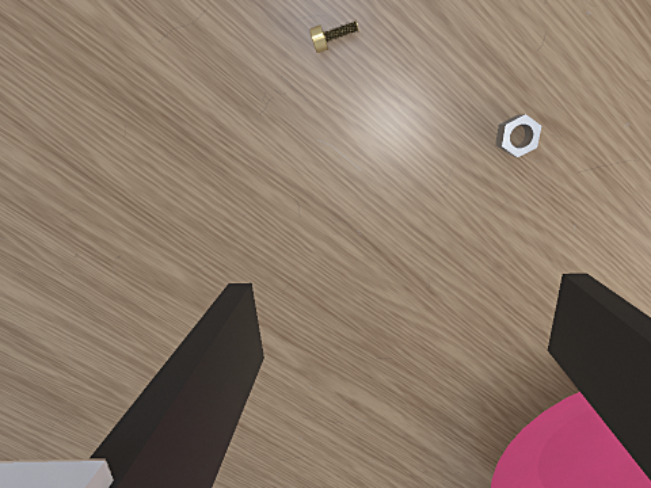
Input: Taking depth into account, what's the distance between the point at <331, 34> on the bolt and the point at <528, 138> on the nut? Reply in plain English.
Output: The distance from the point at <331, 34> on the bolt to the point at <528, 138> on the nut is 11.9 centimetres.
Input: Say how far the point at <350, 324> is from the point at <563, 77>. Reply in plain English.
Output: From the point at <350, 324> to the point at <563, 77> it is 19.5 centimetres.
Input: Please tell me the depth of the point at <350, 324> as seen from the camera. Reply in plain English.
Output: The camera sees the point at <350, 324> at a depth of 23.6 centimetres.
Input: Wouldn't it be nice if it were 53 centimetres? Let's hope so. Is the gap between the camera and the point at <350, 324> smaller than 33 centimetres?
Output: yes
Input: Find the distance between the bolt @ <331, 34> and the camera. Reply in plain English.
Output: The bolt @ <331, 34> is at a depth of 16.9 centimetres.
